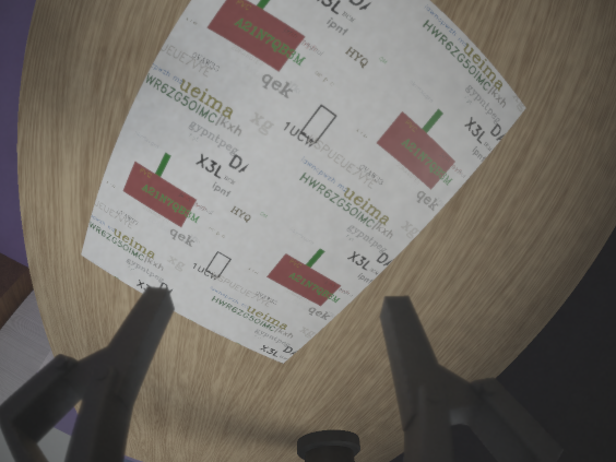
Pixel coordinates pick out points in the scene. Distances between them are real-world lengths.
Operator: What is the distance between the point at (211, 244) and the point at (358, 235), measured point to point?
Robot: 10.4 cm
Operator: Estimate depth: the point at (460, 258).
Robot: 22.8 cm
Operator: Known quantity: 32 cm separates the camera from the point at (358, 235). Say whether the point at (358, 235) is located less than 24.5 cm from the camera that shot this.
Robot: No
